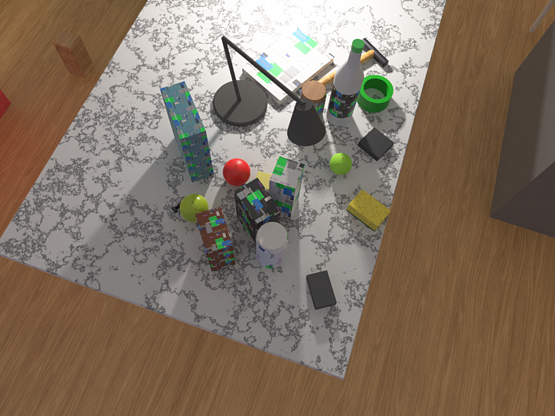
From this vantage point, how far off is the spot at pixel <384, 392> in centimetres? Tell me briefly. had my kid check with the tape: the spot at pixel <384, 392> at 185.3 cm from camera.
No need to estimate: it's 185.3 cm.
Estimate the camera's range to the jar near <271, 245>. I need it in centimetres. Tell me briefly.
109.7 cm.
